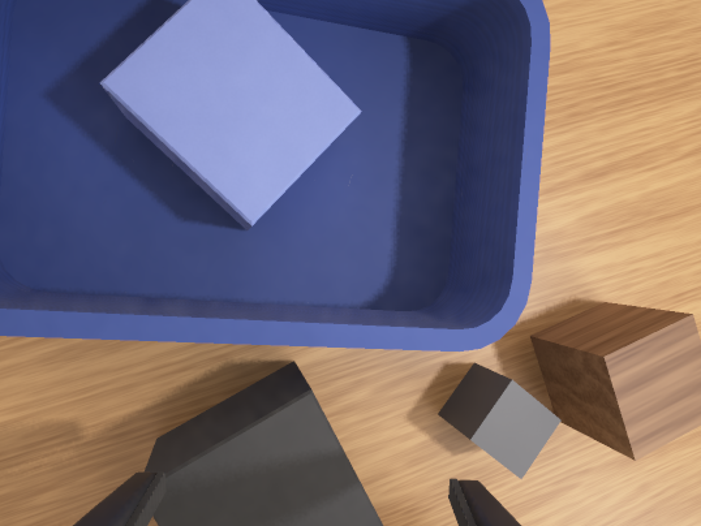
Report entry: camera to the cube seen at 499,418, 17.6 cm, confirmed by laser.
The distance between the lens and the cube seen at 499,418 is 17.6 cm.
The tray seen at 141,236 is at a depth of 16.4 cm.
